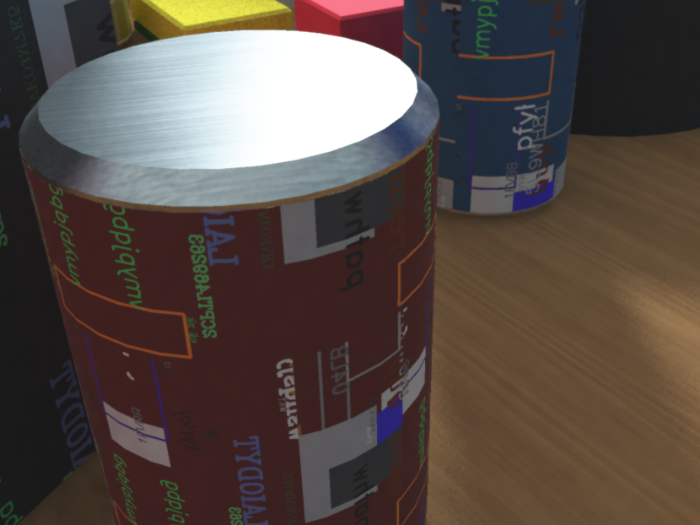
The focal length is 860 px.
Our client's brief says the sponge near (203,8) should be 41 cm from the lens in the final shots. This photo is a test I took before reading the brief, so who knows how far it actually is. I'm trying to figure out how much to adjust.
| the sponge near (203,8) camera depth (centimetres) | 49.3 |
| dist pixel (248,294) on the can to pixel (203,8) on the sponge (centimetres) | 39.6 |
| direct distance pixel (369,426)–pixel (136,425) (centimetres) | 4.2 |
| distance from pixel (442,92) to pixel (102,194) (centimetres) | 20.1 |
